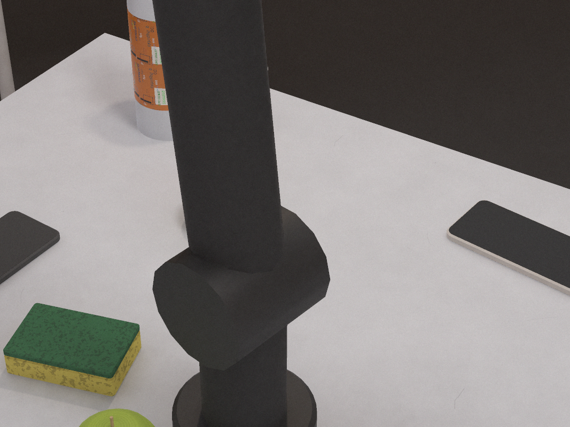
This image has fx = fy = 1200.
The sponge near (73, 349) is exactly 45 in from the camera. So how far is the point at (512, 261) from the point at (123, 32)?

around 78 in

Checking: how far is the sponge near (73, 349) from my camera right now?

45 in

